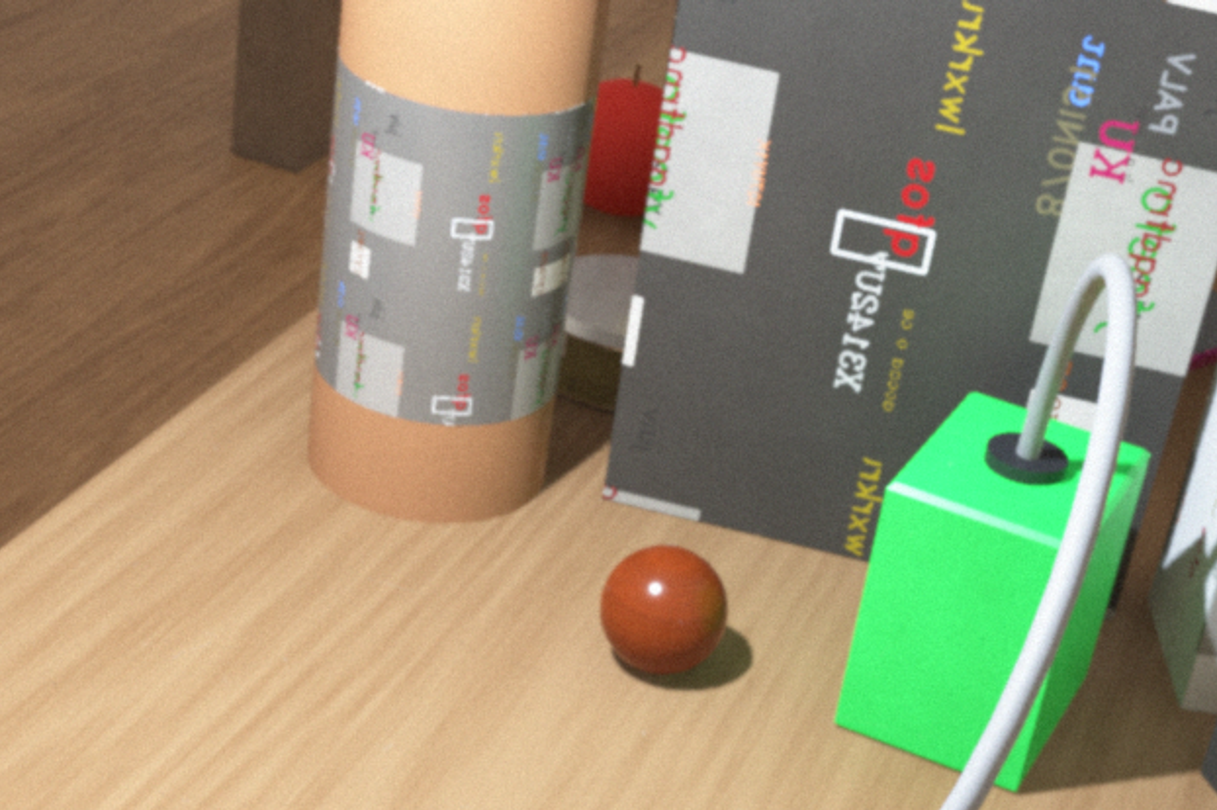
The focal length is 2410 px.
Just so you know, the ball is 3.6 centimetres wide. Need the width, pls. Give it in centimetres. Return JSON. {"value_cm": 3.6}
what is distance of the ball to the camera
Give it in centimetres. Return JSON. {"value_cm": 67.5}
